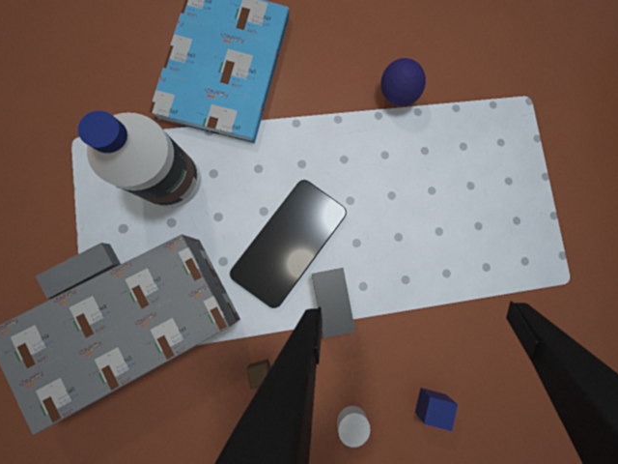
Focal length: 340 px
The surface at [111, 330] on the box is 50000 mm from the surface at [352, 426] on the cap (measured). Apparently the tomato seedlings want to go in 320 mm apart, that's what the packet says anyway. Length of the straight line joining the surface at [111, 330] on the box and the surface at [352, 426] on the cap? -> About 265 mm, going by the photo. Is 50000 mm a typo?
